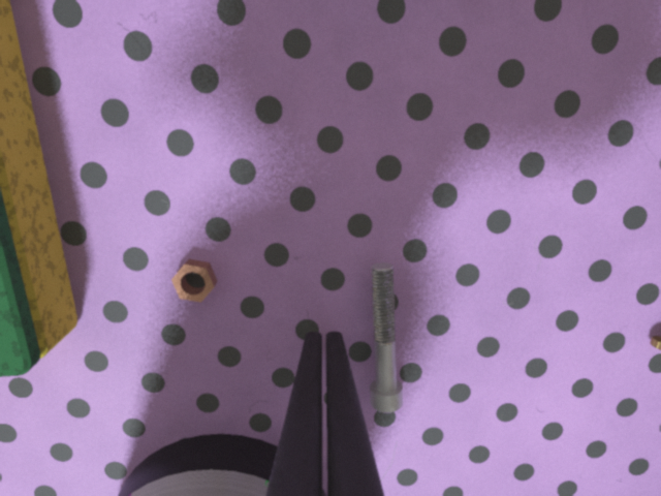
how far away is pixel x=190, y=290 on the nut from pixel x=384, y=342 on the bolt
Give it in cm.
About 5.4 centimetres apart.
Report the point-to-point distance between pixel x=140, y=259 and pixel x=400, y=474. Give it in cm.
Roughly 10.2 centimetres.
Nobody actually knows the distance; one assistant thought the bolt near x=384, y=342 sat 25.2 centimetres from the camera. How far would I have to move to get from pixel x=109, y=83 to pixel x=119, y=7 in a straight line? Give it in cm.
About 1.7 centimetres.
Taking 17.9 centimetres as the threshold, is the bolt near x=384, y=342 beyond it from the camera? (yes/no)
No
